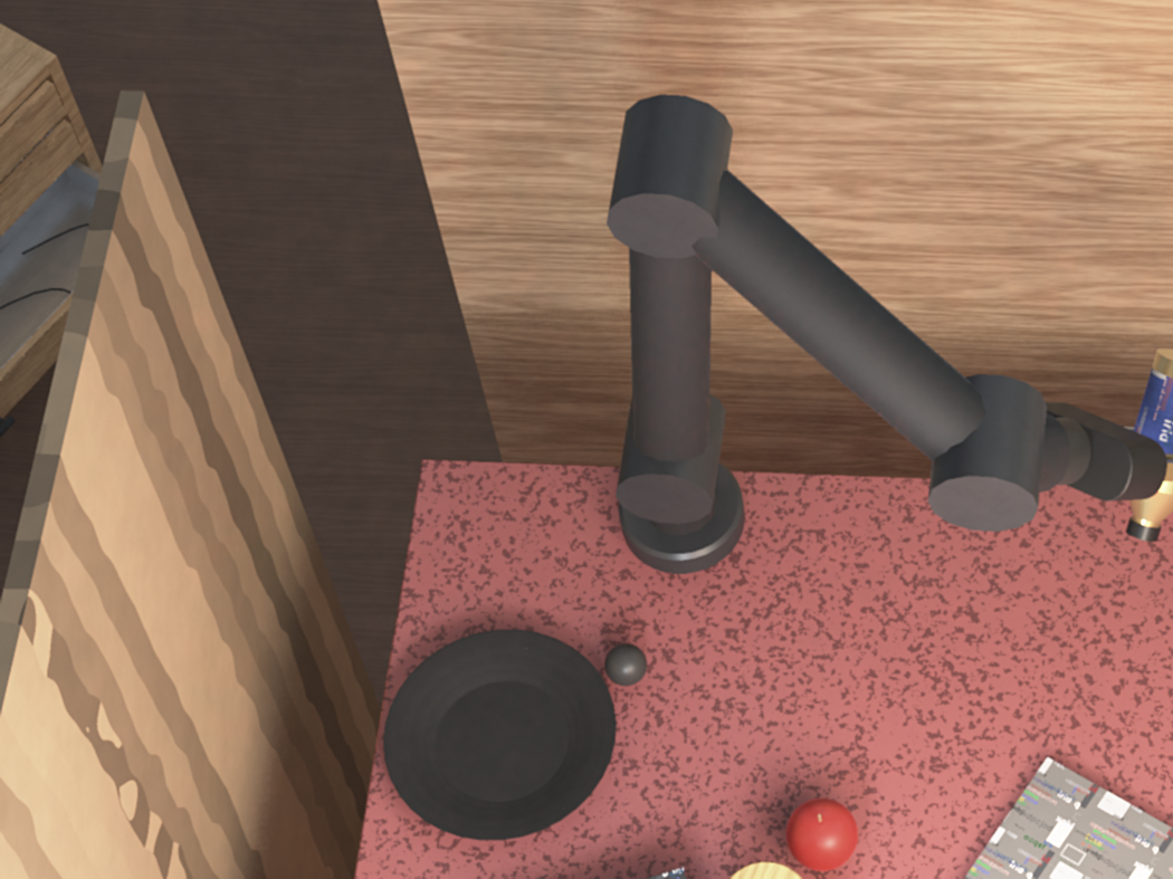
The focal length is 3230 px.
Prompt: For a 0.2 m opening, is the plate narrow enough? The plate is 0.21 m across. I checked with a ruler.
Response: No

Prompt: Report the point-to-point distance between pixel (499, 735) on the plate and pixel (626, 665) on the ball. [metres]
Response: 0.13 m

